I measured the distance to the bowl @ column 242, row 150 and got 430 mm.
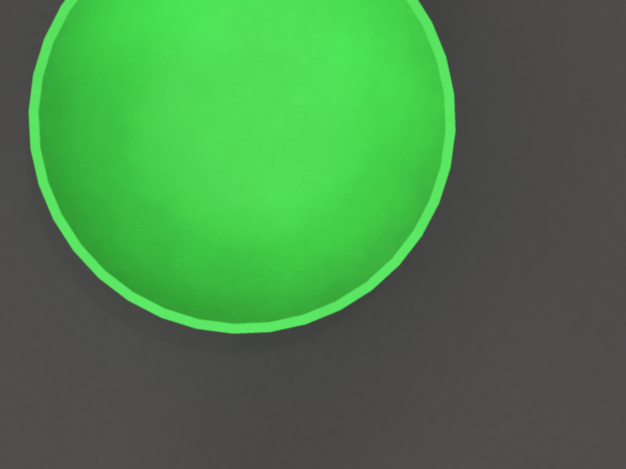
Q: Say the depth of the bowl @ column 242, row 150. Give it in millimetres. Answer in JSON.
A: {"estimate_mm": 430}
